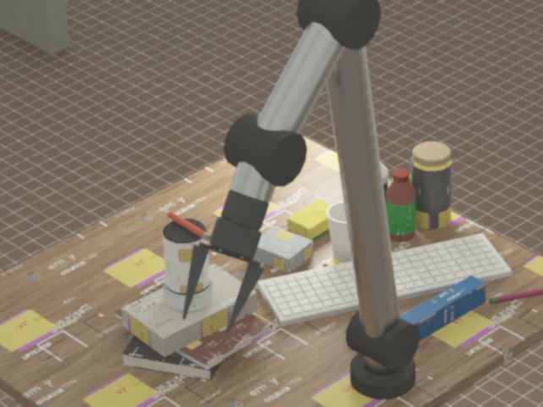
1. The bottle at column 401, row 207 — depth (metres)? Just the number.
3.8
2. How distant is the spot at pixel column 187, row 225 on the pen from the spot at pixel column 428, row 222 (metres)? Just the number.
0.56
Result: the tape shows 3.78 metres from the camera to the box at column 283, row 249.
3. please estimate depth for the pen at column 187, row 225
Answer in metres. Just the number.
3.5
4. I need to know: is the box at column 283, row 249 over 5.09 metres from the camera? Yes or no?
no
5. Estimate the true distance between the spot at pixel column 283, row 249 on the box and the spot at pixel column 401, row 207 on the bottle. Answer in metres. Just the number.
0.23
